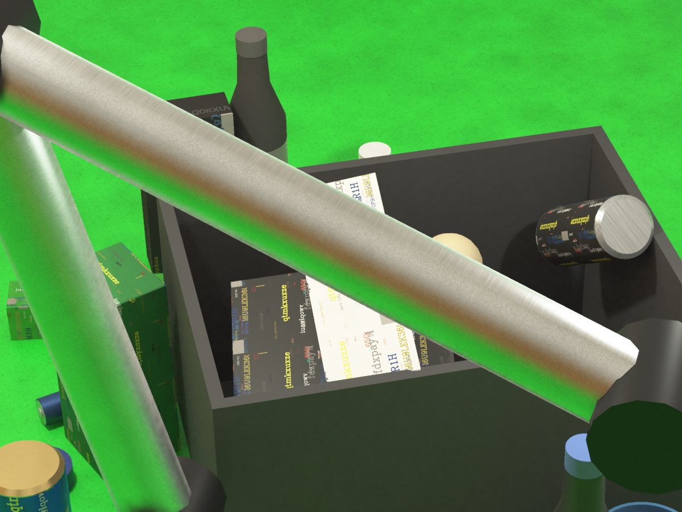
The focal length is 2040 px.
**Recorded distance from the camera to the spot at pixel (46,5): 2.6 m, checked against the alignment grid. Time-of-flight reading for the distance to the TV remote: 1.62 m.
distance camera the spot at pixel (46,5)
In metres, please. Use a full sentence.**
The depth of the spot at pixel (46,5) is 2.6 m.

